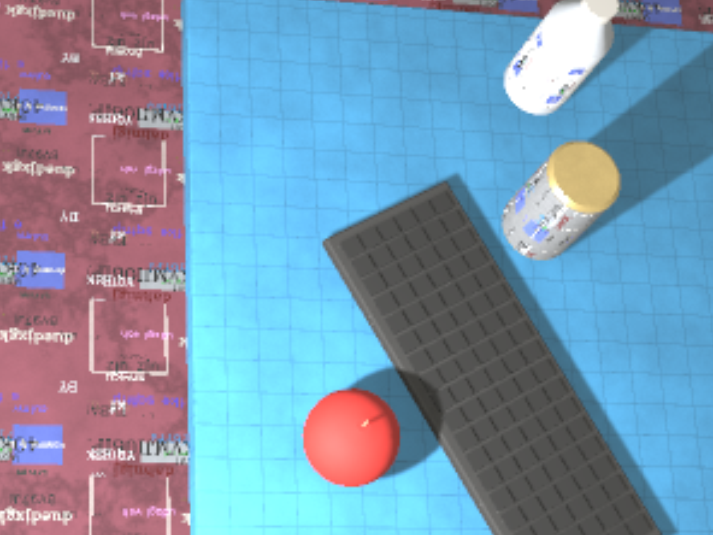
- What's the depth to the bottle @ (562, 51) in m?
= 1.67
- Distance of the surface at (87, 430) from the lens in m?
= 2.4
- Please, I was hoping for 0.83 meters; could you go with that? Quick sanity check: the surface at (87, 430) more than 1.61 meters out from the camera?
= yes
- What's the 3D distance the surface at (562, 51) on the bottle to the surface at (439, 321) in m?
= 0.26
